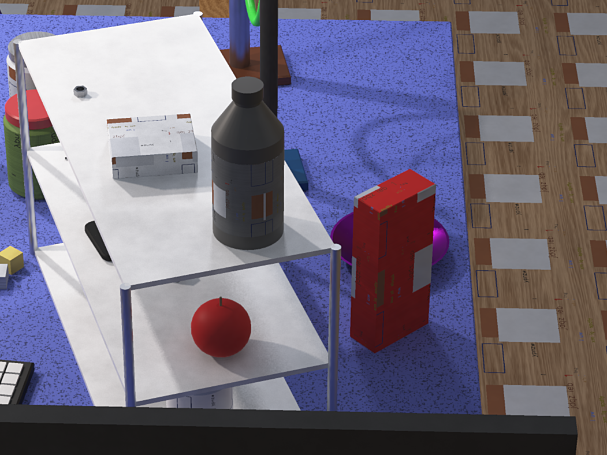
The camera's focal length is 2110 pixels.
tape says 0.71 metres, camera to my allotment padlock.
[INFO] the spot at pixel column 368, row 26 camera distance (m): 2.95
